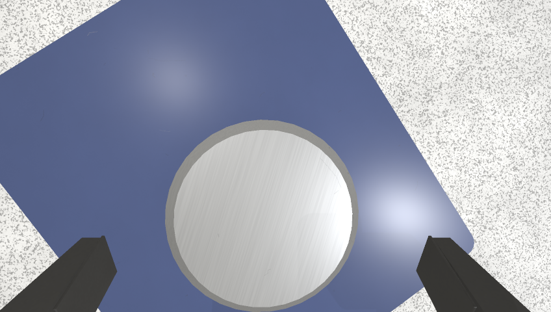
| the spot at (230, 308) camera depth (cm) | 22.3 |
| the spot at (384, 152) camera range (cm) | 23 |
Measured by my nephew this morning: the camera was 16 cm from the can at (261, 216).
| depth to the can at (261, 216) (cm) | 16 |
